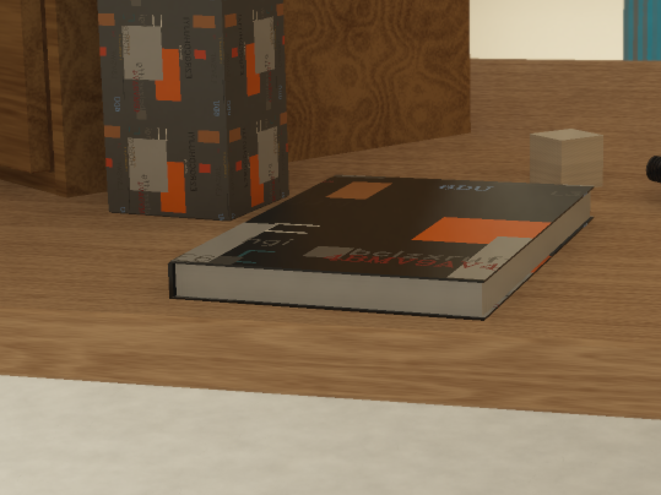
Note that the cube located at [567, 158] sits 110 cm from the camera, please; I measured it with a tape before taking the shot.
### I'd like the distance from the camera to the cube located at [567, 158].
110 cm from the camera.

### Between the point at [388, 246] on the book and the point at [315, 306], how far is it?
I get 6 cm.

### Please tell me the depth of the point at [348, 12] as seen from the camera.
The camera is 124 cm from the point at [348, 12].

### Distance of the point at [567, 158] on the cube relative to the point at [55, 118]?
31.6 cm

